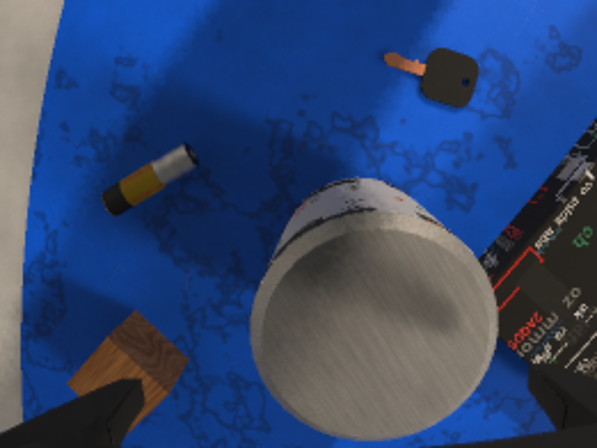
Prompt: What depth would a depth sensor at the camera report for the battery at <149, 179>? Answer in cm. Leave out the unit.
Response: 23.7

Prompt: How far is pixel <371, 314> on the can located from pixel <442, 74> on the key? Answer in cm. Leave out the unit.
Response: 13.8

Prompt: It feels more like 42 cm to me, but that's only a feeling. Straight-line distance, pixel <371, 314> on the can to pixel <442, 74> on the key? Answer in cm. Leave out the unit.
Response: 13.8

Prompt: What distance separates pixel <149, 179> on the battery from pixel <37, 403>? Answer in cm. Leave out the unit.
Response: 16.6

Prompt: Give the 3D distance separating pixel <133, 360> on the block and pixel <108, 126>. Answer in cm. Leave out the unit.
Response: 11.5

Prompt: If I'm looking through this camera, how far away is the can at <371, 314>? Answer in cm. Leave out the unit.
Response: 14.3

